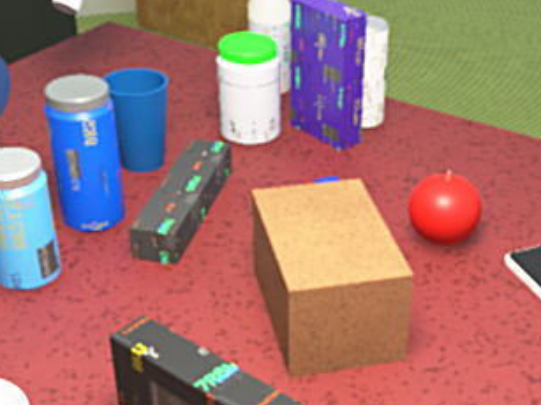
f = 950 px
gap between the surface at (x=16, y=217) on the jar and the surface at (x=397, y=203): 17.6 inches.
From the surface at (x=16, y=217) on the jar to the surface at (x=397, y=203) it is 17.6 inches.
